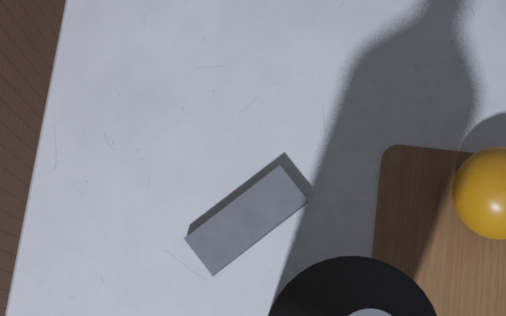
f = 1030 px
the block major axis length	8.6 cm
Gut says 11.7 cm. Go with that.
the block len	8.6 cm
